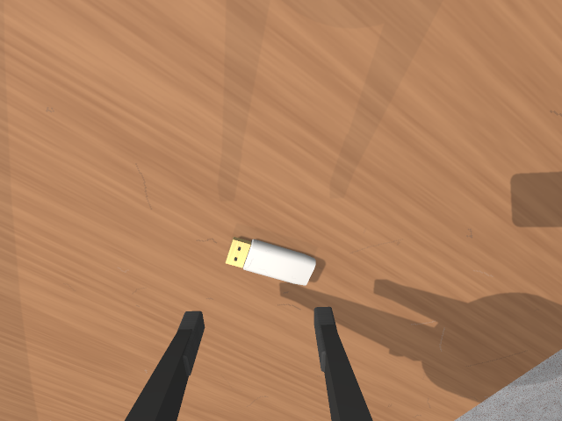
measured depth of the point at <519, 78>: 4.5 inches
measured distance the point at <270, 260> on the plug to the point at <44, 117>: 4.4 inches
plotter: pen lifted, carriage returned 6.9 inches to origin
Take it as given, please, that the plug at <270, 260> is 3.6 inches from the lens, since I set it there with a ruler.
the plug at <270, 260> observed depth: 3.6 inches
